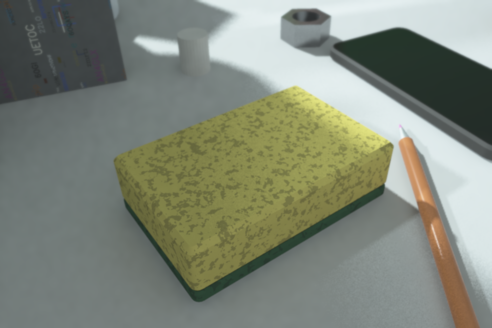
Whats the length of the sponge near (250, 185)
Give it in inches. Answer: Approx. 4 inches
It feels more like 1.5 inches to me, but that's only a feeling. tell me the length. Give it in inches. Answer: Approx. 4 inches
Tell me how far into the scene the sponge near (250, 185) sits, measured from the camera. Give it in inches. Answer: Approx. 6.8 inches
